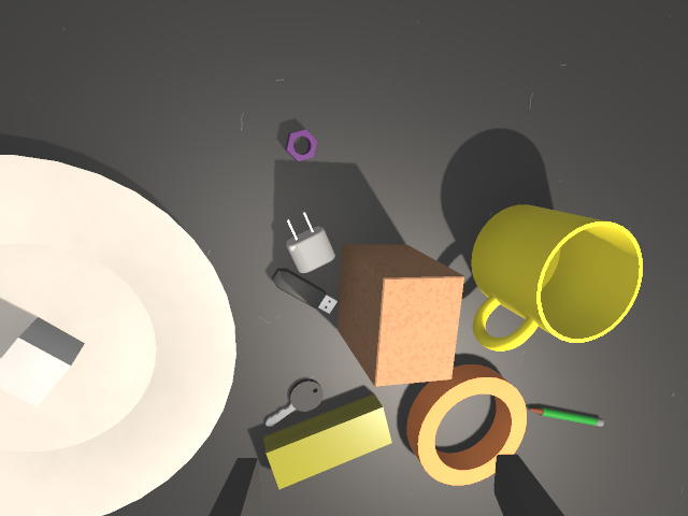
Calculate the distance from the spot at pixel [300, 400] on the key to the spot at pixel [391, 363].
about 121 mm
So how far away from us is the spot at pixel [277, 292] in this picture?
about 348 mm
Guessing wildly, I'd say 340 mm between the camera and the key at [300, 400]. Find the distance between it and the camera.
about 372 mm
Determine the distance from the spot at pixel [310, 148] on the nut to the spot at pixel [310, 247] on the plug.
about 69 mm
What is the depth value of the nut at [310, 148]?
about 319 mm
